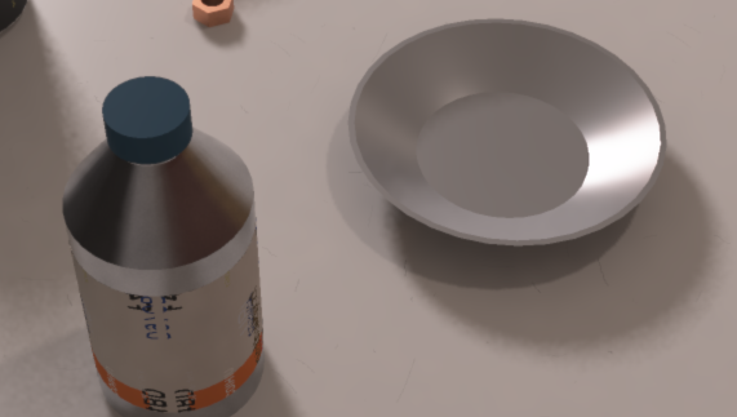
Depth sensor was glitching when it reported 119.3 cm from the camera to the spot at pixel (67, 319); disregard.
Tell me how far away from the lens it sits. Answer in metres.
approx. 0.617 meters
